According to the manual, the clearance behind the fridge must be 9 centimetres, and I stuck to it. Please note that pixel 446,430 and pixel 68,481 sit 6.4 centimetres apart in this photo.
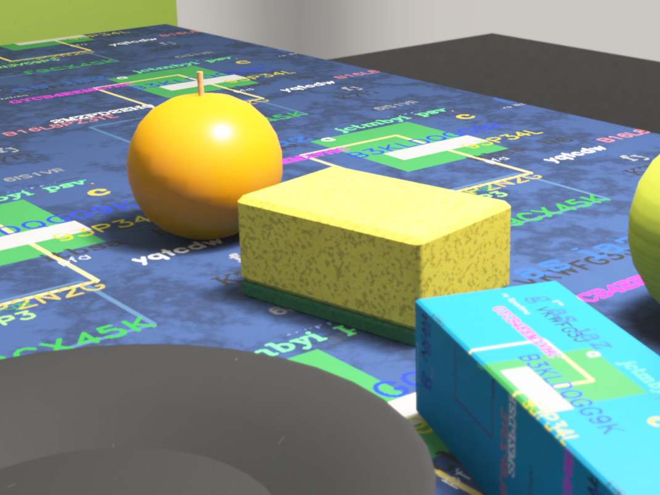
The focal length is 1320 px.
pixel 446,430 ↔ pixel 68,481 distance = 6.4 centimetres
